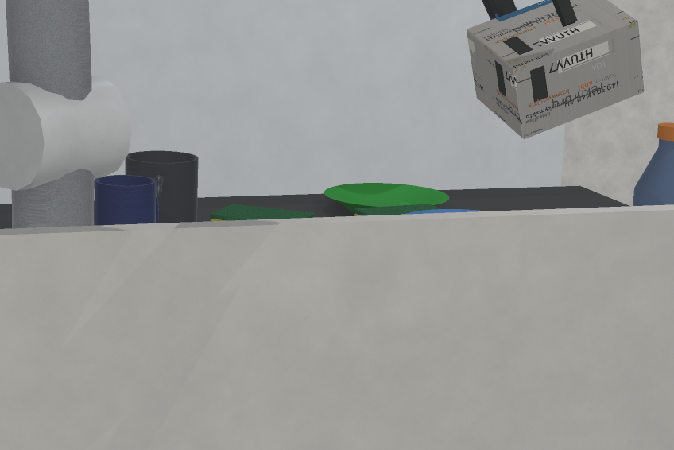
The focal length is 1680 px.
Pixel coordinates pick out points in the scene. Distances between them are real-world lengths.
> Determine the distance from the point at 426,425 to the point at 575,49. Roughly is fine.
That's roughly 14 in.
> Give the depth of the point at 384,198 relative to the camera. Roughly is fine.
It's 90 in away.
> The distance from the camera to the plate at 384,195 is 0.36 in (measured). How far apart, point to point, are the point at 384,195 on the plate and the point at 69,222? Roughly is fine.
Around 32 in, point to point.
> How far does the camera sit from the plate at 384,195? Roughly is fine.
0.36 in can't be right. It looks like about 90 in.
